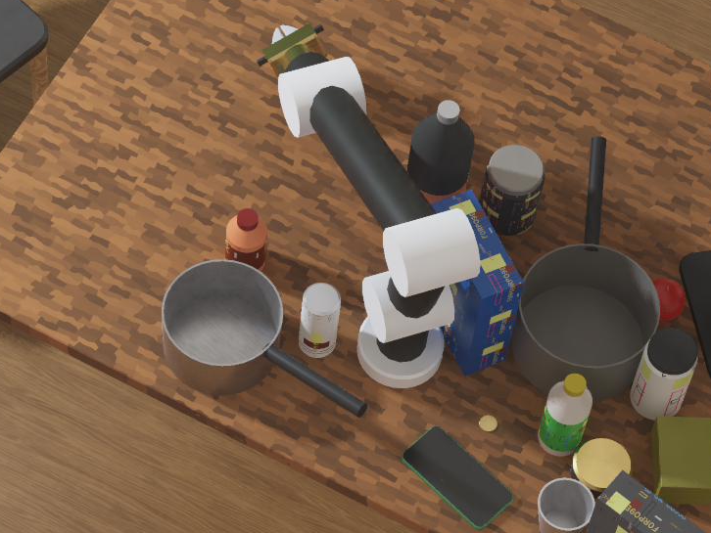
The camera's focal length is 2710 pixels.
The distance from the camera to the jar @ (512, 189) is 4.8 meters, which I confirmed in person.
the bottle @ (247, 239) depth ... 4.76 meters
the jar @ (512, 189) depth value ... 4.8 meters
